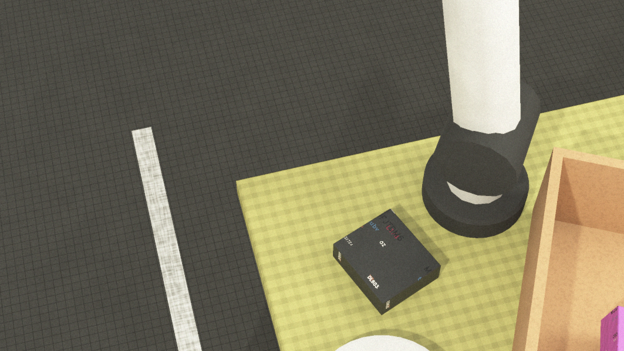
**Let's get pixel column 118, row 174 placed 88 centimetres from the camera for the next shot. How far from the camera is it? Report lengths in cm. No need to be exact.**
214 centimetres

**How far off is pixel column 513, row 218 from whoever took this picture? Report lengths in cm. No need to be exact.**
112 centimetres

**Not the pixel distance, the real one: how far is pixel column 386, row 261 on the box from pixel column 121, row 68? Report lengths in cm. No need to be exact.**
135 centimetres

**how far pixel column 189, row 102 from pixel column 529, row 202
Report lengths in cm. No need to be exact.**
121 centimetres

